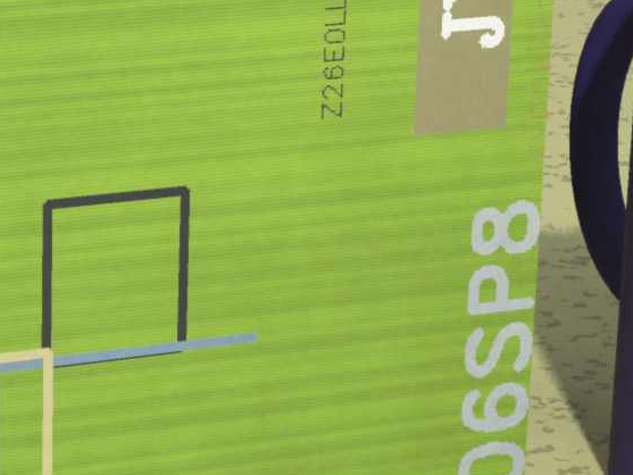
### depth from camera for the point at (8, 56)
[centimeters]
About 36.9 cm

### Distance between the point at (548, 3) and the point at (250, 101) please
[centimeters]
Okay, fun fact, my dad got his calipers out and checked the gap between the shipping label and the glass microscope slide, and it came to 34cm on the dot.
About 4.2 cm

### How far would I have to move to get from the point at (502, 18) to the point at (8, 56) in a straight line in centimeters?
About 6.6 cm

